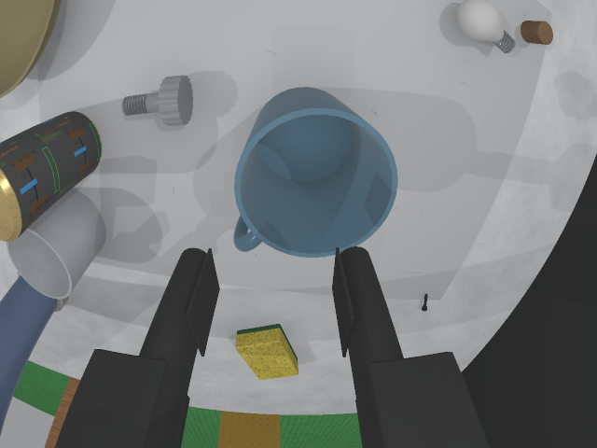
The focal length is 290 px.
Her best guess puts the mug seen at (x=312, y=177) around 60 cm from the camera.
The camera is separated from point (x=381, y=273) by 32 cm.
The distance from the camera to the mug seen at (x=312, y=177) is 25 cm.
